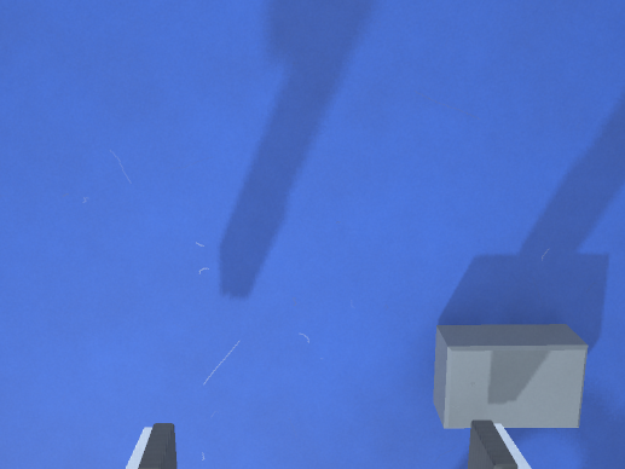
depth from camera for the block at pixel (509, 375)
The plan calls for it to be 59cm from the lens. about 19cm
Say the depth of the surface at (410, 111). about 18.8cm
